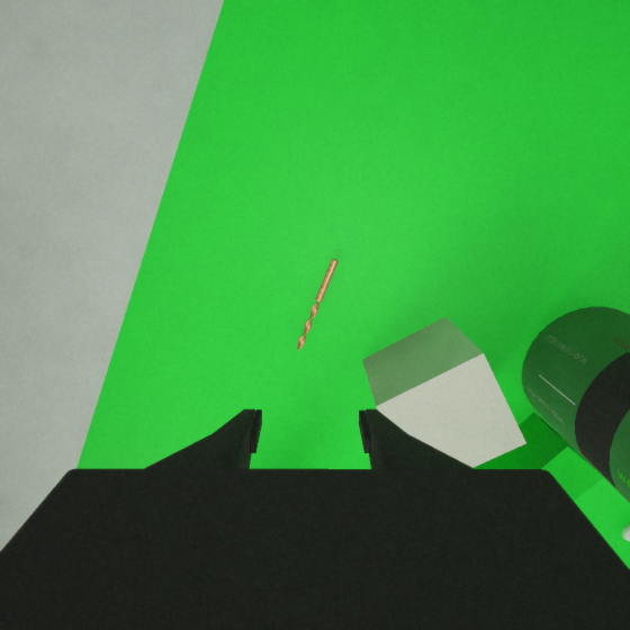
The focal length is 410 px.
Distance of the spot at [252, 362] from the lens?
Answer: 21.5 cm
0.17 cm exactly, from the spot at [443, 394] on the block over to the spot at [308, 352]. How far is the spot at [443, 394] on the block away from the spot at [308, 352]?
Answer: I think there's been a mix-up: it looks like 7.4 cm, not 0.17 cm.
